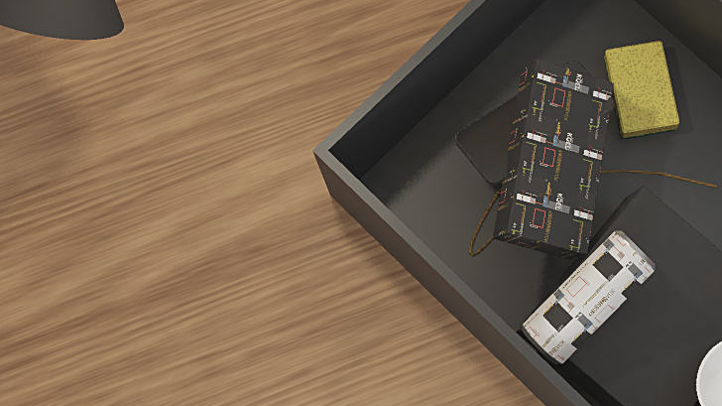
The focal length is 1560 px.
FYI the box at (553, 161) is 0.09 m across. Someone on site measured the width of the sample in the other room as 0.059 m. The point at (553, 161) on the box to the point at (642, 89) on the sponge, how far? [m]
A straight line from the point at (553, 161) on the box to the point at (642, 89) on the sponge would be 0.17 m long.
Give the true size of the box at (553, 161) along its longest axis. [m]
The span of the box at (553, 161) along its longest direction is 0.18 m.
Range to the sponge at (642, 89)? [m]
The camera sees the sponge at (642, 89) at a depth of 1.58 m.
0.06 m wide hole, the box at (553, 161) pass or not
No.
